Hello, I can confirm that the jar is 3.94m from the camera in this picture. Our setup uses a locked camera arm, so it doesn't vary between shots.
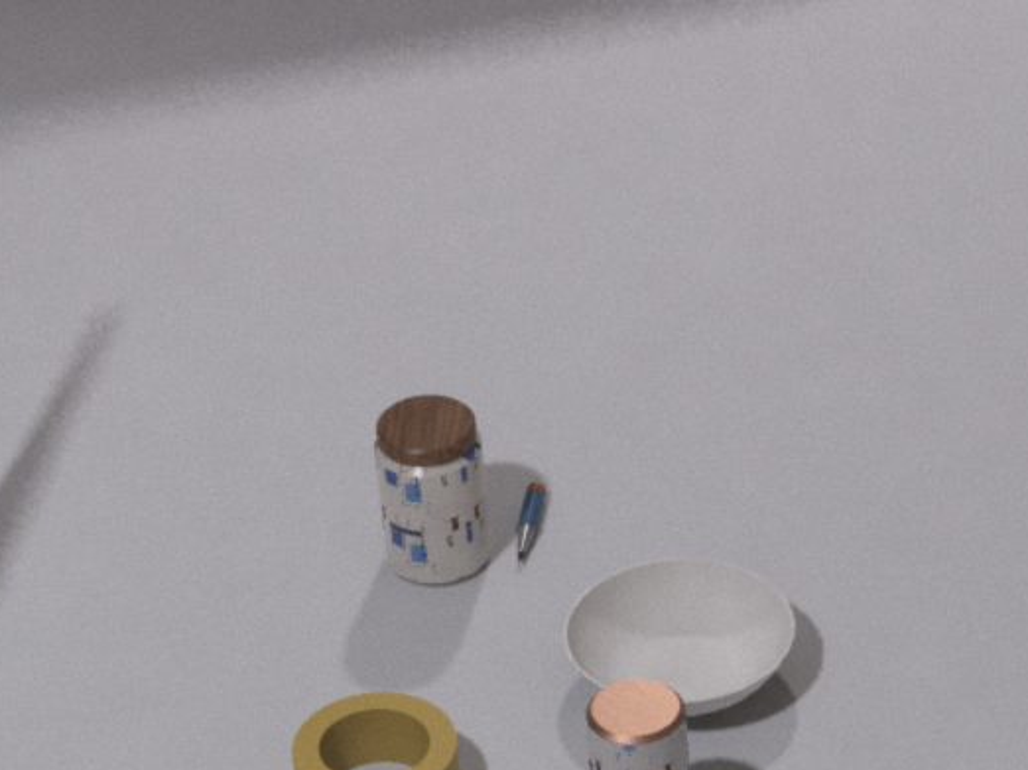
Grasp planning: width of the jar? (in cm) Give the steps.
Depth ≈ 394.0 cm, as given
Edges: (378, 494), (486, 484)
Size in pixels = sqrt((486 - 378)^2 + (494 - 484)^2) = 108 px
Focal length ≈ 4560 px
True size = depth * size in pixels / focal length = 394.0 * 108 / 4560 = 9.3 cm
